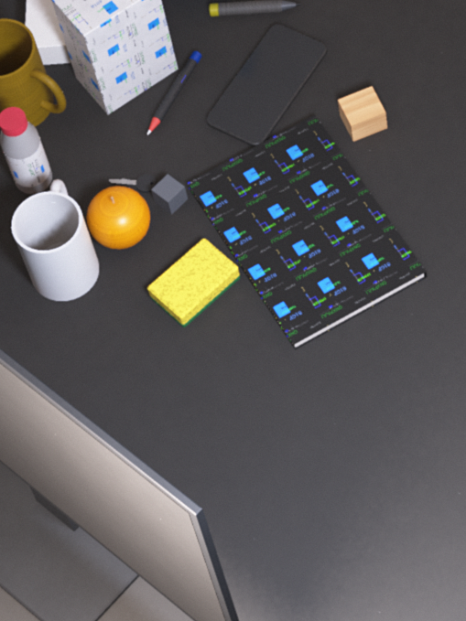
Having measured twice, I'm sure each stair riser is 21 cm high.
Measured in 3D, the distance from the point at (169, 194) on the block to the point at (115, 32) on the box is 19 cm.
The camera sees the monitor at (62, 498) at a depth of 215 cm.
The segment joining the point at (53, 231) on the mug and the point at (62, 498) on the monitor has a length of 40 cm.
